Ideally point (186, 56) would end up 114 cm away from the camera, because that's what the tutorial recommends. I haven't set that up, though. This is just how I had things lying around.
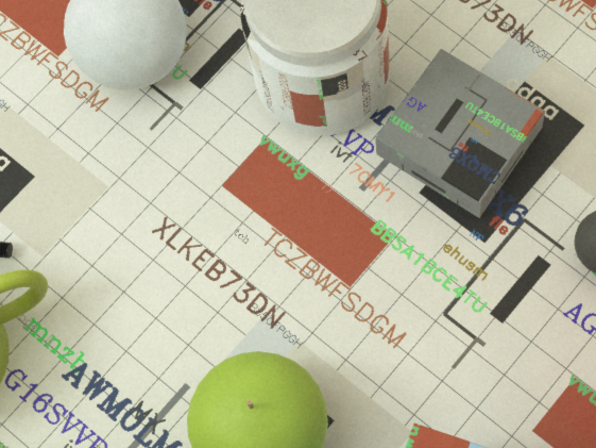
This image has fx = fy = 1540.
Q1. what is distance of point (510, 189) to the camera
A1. 93.6 cm

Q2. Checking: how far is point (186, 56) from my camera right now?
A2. 98.3 cm

